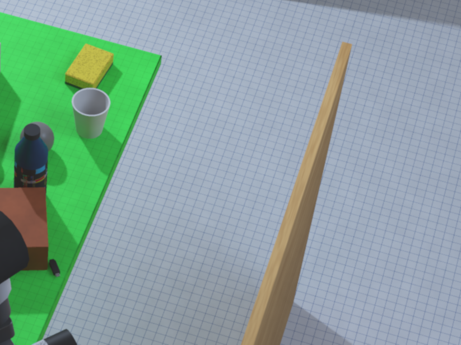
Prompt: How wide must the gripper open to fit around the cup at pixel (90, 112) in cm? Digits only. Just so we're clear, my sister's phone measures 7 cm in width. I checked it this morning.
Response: 6

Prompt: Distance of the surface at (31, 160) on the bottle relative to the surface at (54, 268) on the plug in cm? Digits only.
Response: 20

